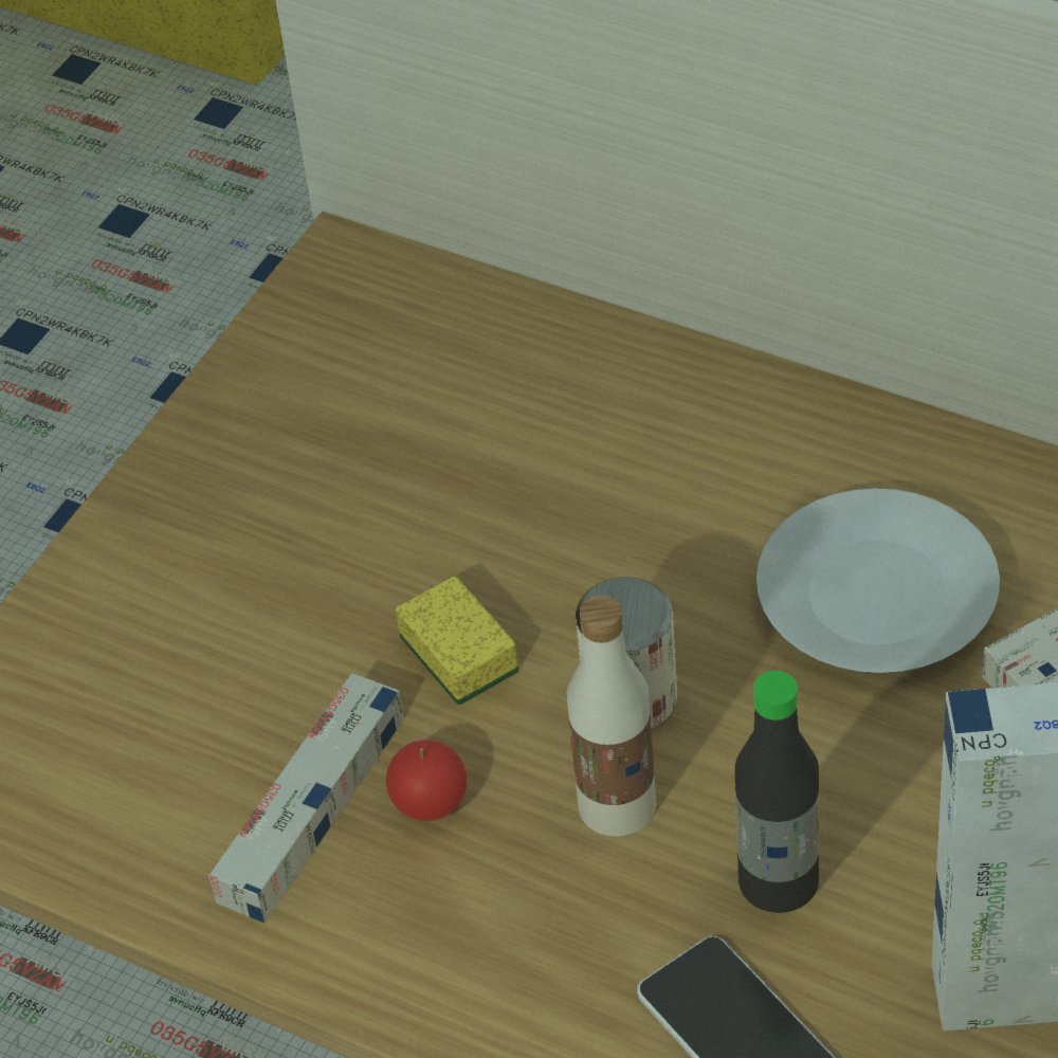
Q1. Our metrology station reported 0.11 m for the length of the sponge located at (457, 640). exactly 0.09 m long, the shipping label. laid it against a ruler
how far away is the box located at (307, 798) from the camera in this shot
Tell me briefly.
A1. The box located at (307, 798) sits 2.55 m from the camera.

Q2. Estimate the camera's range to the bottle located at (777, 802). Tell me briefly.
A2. The camera sees the bottle located at (777, 802) at a depth of 2.37 m.

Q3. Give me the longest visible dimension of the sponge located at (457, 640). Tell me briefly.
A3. Along its longest axis, the sponge located at (457, 640) measures 0.11 m.

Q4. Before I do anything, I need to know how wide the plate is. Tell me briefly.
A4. In reality, the plate is 0.22 m wide.

